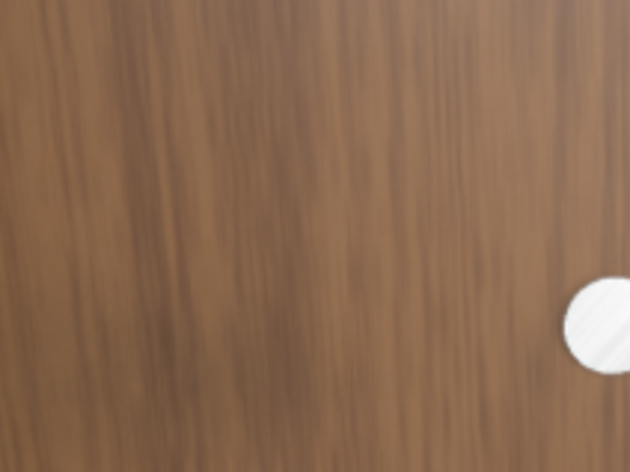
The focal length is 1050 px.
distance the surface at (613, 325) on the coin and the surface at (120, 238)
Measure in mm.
~123 mm

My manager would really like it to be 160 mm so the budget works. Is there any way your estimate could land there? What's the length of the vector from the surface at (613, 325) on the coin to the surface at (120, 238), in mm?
About 123 mm, straight-line.

